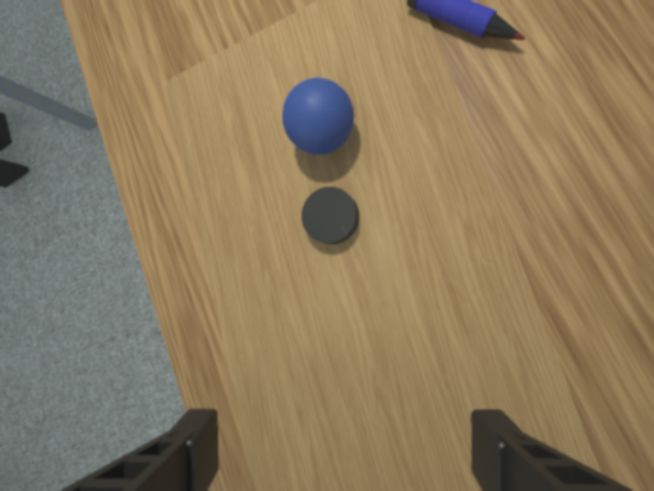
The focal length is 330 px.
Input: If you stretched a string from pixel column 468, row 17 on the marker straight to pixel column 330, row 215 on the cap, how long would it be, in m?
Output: I get 0.18 meters.
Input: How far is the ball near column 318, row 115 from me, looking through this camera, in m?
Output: Its depth is about 0.234 meters.
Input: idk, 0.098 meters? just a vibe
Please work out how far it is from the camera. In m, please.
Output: Close to 0.234 meters.
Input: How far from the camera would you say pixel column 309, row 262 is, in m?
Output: That's 0.284 meters.
